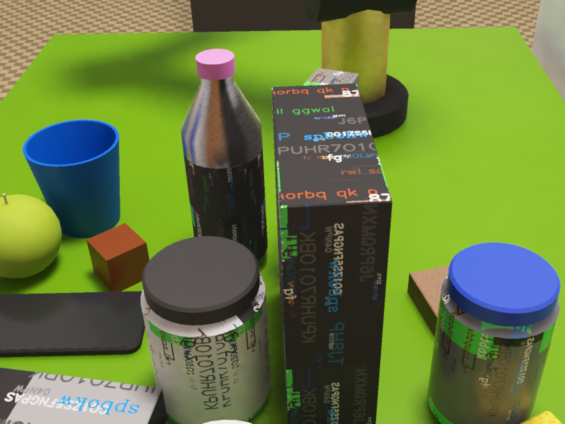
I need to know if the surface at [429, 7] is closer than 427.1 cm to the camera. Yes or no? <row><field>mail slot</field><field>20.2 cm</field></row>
yes
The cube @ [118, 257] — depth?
61.5 cm
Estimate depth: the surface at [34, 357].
57.2 cm
